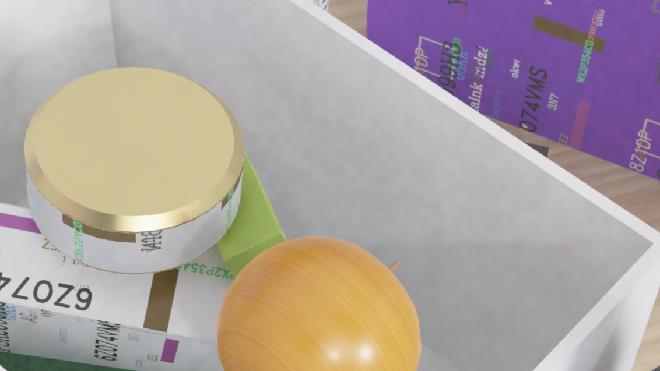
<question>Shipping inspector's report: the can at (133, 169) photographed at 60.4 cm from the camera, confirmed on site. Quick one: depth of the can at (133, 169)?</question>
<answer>60.4 cm</answer>
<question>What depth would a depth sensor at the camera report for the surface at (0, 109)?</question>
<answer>Approx. 72.1 cm</answer>
